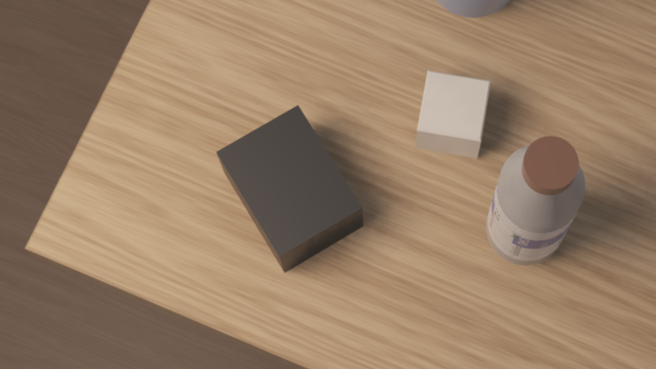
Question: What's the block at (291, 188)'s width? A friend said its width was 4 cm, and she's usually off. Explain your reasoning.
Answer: Distance from the camera ≈ 88.4 cm
Edges: (248, 213), (333, 162)
Size in pixels = sqrt((333 - 248)^2 + (213 - 162)^2) = 99 px
Focal length ≈ 1450 px
Real size = distance from the camera * size in pixels / focal length = 88.4 * 99 / 1450 = 6.0 cm
